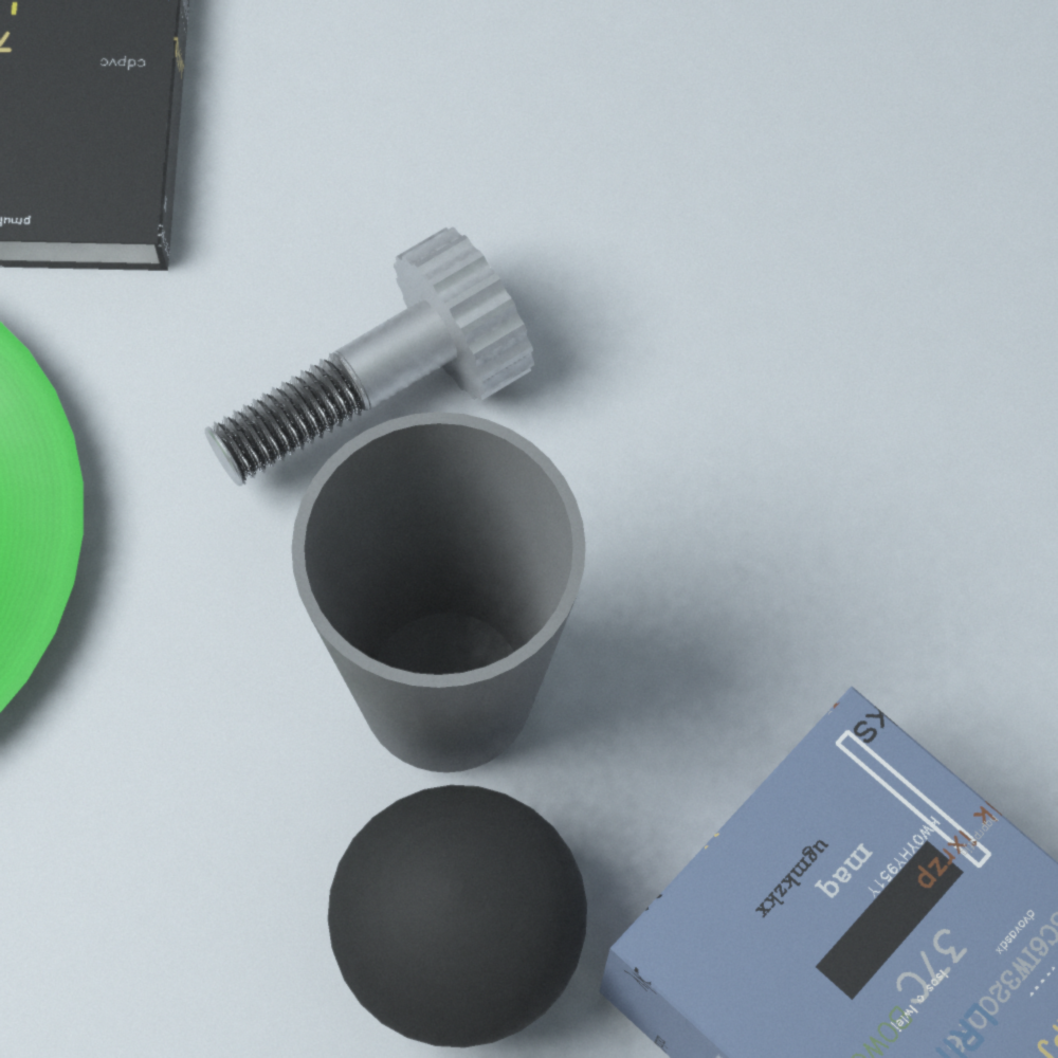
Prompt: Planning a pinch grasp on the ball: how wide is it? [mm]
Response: My estimate is 65 mm.

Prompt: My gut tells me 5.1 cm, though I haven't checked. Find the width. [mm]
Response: 65 mm, roughly.

